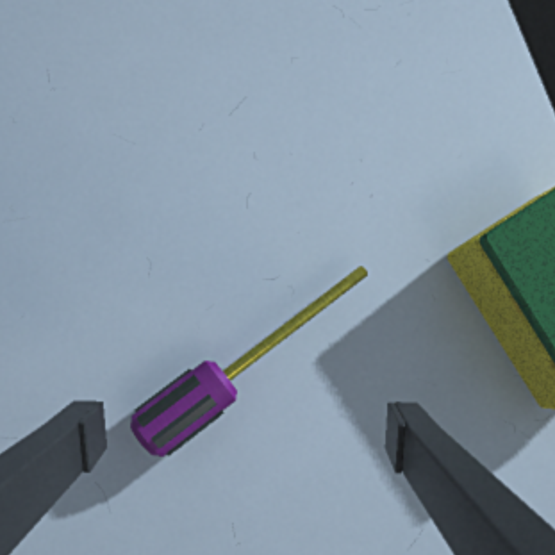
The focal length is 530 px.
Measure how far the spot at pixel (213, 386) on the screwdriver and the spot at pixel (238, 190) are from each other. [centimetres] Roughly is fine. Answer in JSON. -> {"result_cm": 9}
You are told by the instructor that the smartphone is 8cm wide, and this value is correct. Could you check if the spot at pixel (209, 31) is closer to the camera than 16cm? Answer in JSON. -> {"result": false}
